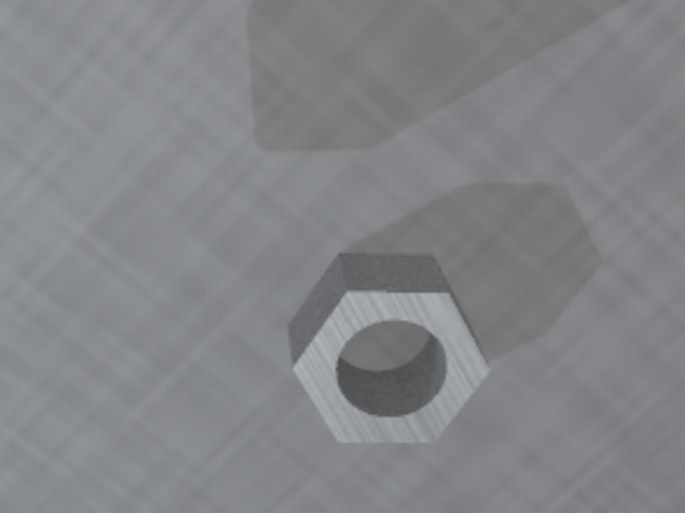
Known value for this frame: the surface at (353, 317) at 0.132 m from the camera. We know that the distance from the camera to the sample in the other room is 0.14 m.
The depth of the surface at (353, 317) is 0.132 m.
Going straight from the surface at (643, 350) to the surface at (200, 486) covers 0.057 m.
